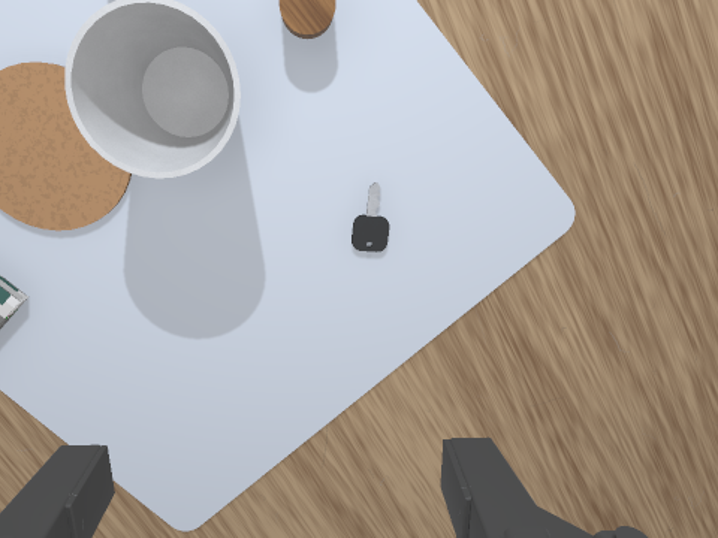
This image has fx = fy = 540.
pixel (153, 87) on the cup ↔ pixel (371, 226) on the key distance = 15.8 centimetres
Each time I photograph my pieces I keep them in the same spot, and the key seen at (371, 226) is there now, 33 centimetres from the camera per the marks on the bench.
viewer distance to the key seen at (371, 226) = 33 centimetres
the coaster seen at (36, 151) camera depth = 29.7 centimetres
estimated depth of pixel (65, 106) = 29.2 centimetres
